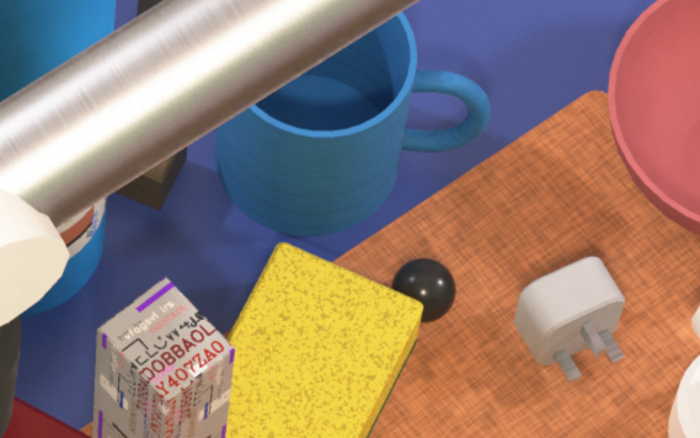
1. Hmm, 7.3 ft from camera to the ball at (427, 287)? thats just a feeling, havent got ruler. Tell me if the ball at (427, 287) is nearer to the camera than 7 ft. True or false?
True
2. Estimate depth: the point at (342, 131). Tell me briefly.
Somewhere near 5.9 ft.
